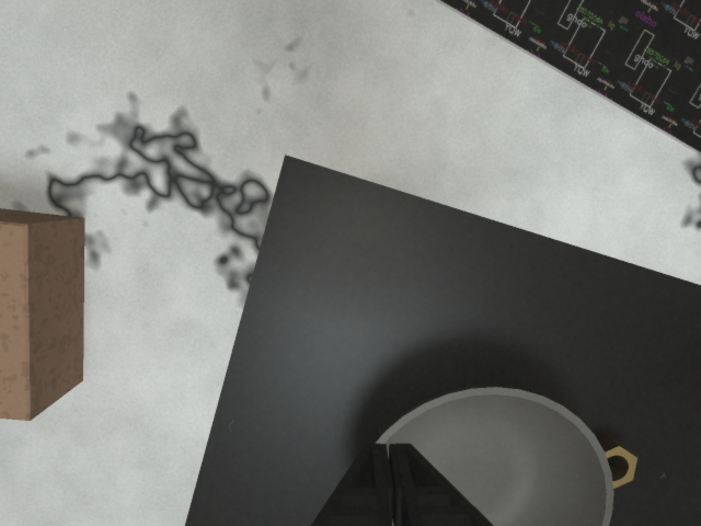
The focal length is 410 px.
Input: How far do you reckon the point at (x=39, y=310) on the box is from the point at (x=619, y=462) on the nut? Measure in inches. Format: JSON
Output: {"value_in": 9.8}
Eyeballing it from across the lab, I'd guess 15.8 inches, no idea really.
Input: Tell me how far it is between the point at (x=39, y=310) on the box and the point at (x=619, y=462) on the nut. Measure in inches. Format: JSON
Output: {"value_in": 9.8}
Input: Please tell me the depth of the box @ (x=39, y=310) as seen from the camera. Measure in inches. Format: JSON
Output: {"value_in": 5.6}
